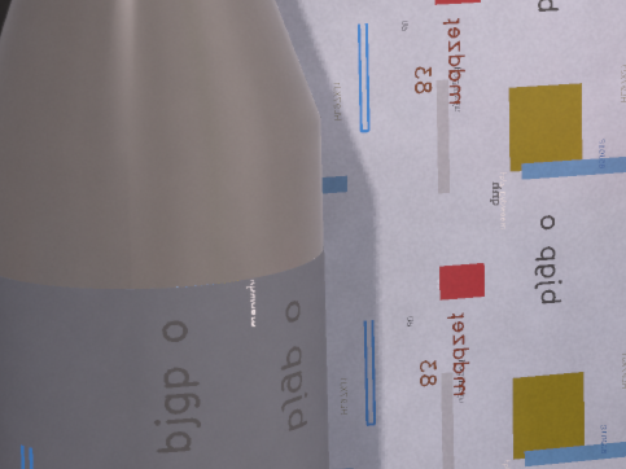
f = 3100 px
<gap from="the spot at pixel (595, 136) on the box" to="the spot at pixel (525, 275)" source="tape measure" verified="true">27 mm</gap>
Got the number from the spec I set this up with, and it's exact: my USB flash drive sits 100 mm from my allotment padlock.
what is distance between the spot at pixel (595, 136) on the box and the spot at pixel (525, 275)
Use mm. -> 27 mm
